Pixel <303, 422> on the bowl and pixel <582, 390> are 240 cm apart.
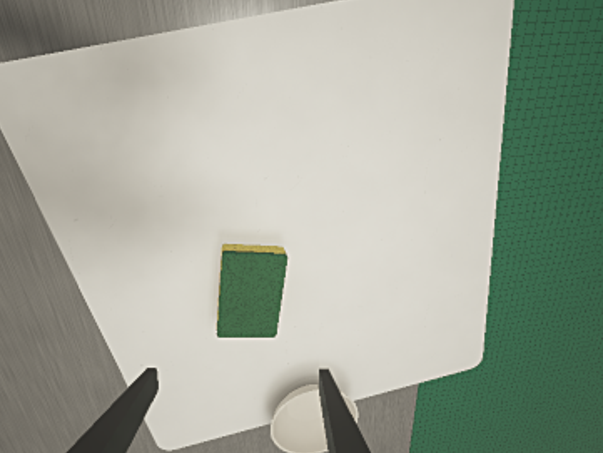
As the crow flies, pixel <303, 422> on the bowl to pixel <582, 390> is 240 cm.
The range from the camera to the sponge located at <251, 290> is 44 cm.
